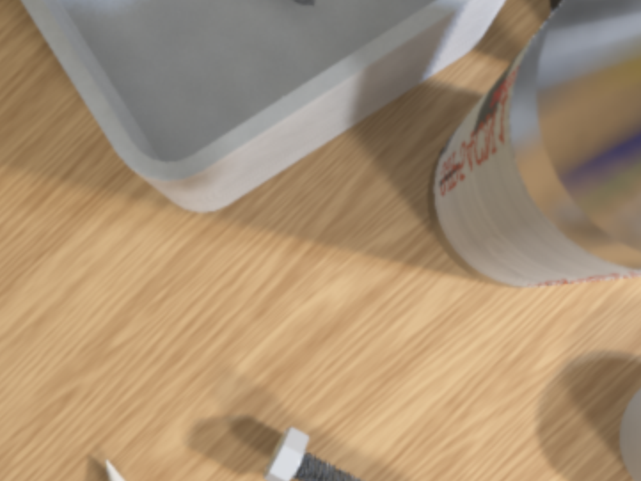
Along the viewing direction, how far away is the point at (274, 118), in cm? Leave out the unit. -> 19.5
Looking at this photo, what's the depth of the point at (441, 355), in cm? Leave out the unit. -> 25
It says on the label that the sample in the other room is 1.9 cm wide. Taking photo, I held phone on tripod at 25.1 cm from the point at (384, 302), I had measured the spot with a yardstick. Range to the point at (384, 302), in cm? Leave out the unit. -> 25.1
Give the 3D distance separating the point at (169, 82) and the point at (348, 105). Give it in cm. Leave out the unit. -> 7.4
